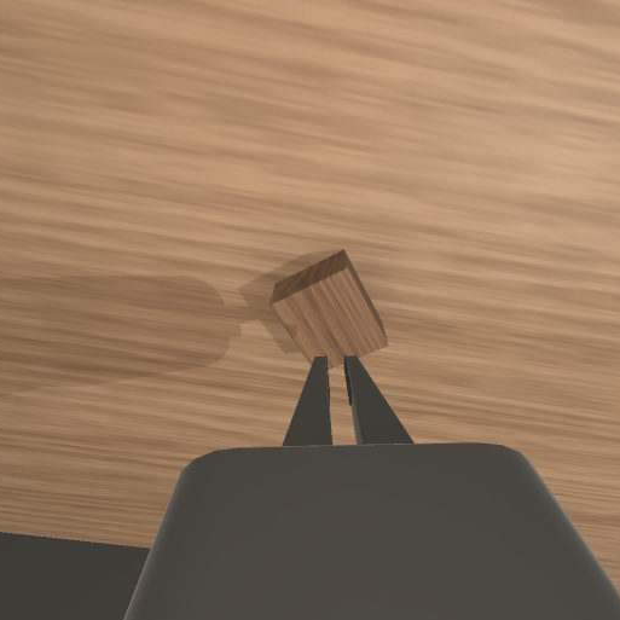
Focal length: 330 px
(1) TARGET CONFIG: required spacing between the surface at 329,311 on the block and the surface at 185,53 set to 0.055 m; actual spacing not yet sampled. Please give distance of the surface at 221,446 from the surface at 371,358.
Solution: 0.148 m
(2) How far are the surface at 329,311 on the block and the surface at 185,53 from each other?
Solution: 0.132 m
